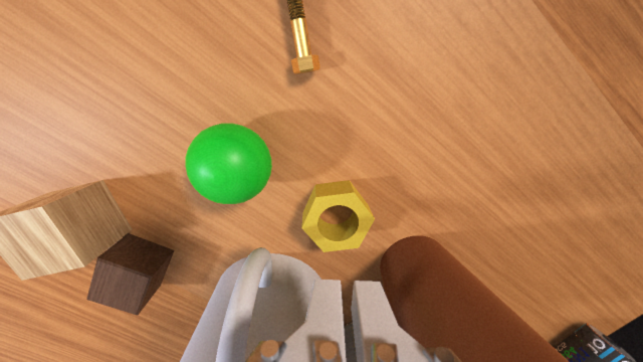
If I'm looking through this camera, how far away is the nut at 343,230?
Roughly 161 millimeters.

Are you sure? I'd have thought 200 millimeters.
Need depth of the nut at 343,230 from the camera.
Roughly 161 millimeters.

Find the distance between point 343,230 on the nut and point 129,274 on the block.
Roughly 132 millimeters.

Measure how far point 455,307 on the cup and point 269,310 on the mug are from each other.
Roughly 93 millimeters.

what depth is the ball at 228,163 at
Roughly 110 millimeters.

